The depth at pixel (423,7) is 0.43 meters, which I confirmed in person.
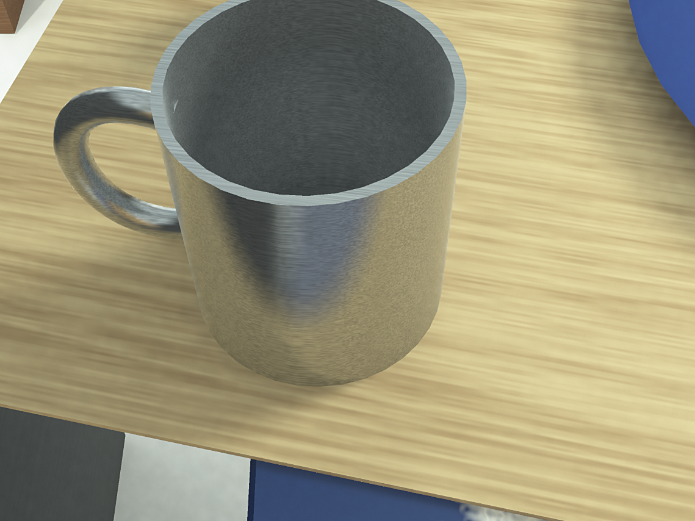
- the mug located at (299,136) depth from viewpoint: 0.34 meters.
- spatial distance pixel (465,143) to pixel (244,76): 0.11 meters.
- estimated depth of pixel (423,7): 0.43 meters.
